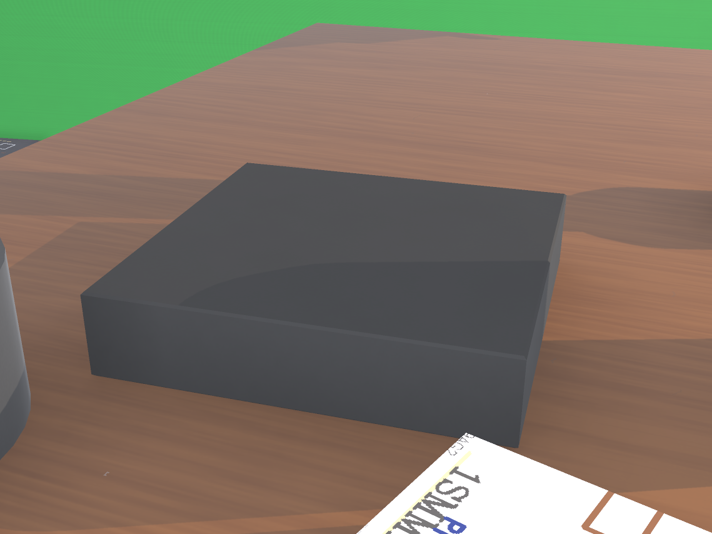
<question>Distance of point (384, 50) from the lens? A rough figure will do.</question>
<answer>73 cm</answer>
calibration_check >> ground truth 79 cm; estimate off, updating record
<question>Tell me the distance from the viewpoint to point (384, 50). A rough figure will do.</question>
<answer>79 cm</answer>
